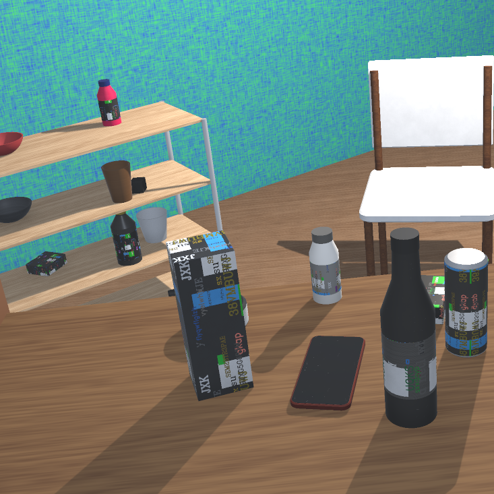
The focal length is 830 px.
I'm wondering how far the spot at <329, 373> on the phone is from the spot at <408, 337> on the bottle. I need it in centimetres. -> 18.1 cm.
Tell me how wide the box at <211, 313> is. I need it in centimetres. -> 7.5 cm.
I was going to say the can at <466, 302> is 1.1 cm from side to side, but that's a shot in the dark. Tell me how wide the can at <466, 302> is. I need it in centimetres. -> 5.2 cm.
